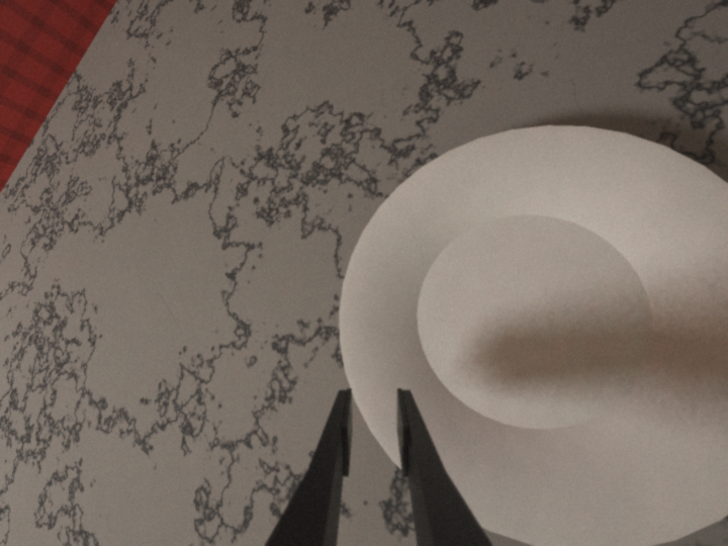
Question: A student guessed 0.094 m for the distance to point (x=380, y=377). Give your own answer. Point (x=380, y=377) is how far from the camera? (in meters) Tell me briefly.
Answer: Point (x=380, y=377) sits about 0.137 m away.

